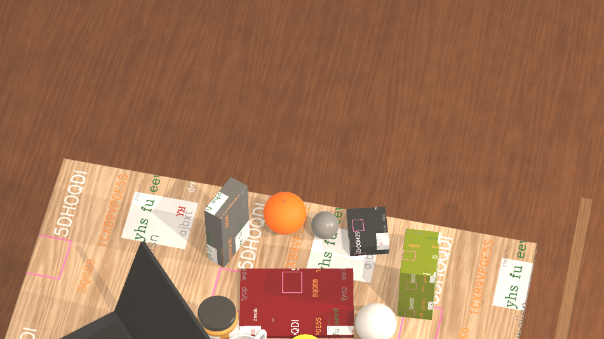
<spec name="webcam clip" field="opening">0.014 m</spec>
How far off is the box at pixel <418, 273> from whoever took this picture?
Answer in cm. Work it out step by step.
Actual span ≈ 6.5 cm
Endpoints: (400, 272), (437, 276)
Apparent span = √((437 - 400)² + (276 - 272)²) = 37 px
Focal length ≈ 2420 px
Distance from the camera = focal length · actual span / apparent span = 2420 · 6.5 / 37 = 425.1 cm
